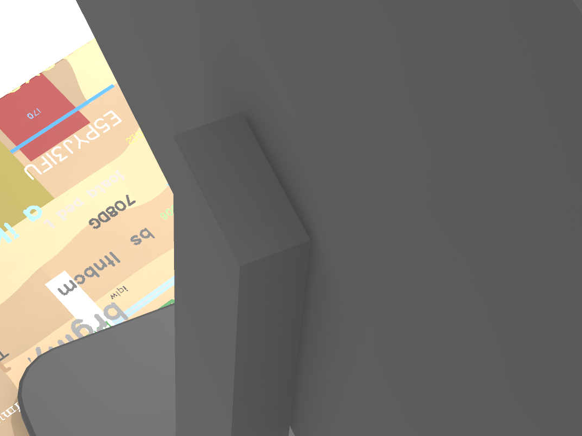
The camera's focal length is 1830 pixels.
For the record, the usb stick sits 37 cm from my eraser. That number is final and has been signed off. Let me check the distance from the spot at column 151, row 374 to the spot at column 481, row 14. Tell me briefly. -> 48.6 cm
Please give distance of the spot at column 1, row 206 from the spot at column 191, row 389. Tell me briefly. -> Looks like 22.8 cm.
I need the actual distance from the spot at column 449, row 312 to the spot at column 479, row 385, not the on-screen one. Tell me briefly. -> 2.1 cm
